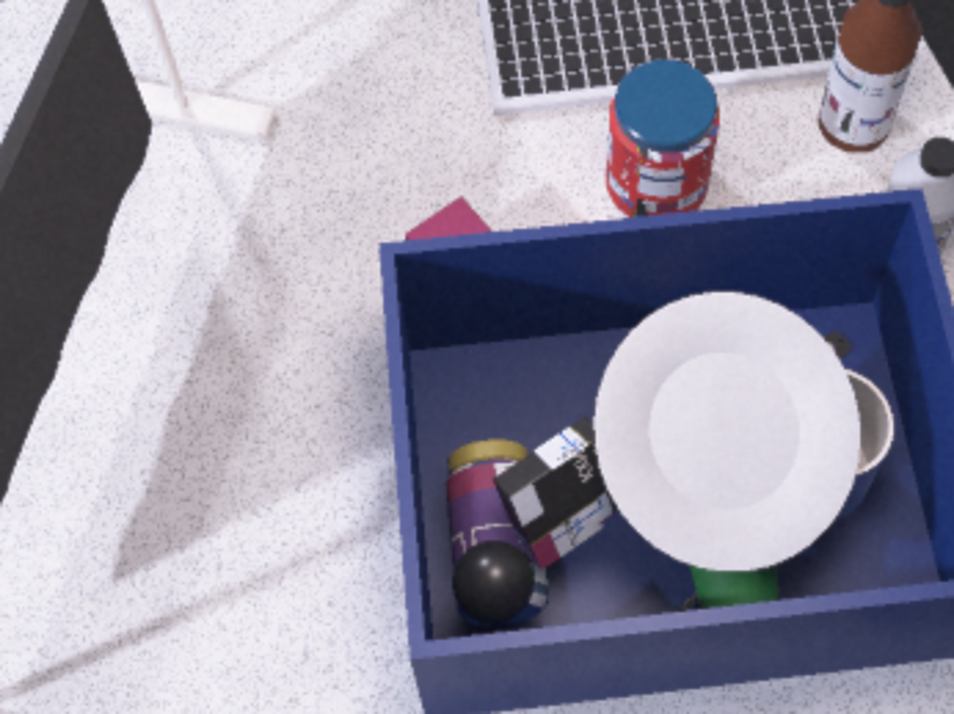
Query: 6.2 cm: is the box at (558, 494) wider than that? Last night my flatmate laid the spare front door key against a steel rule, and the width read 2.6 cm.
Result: yes
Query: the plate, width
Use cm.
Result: 19.1 cm
